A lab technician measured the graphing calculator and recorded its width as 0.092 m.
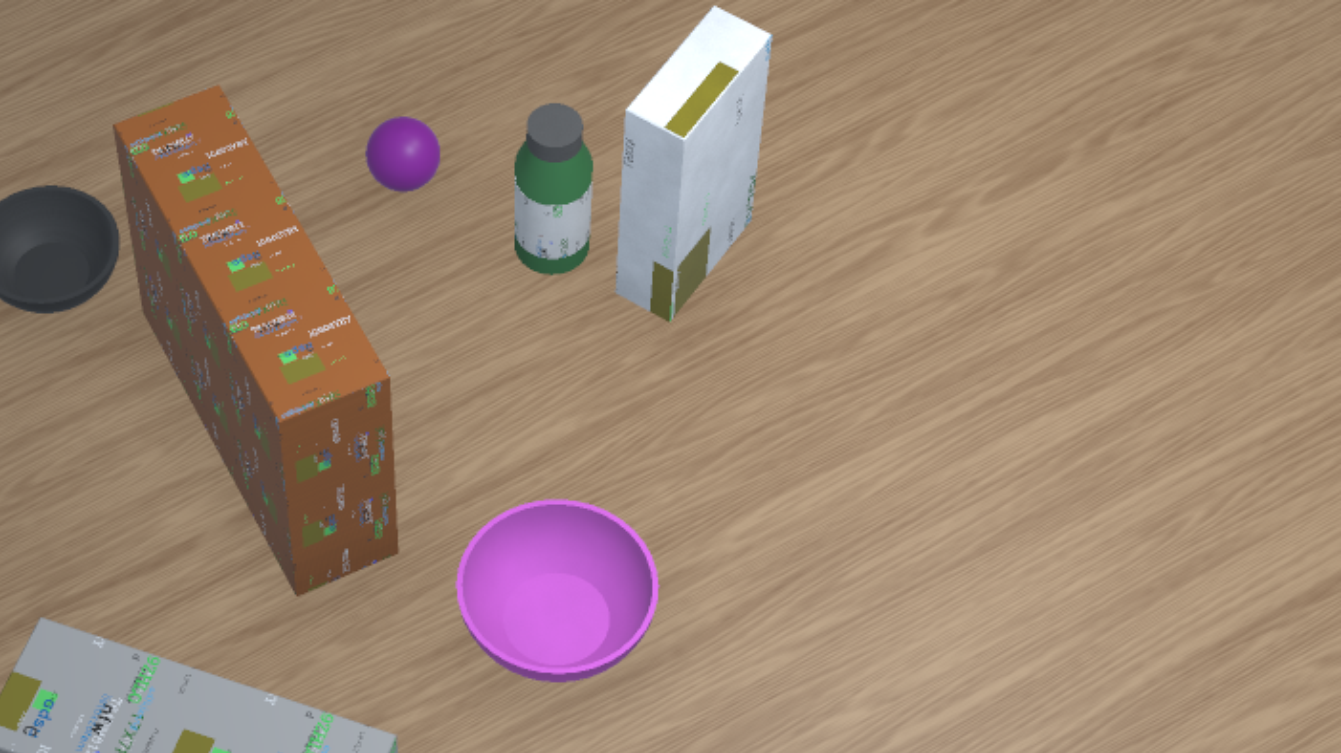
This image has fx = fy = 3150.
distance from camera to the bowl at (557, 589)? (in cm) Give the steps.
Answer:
Physical size ≈ 10.2 cm
Opposite edges: (458, 590), (657, 590)
Apparent size = 657 - 458 = 199 px
Depth = focal length · physical size / apparent size = 3150 · 10.2 / 199 = 161.5 cm
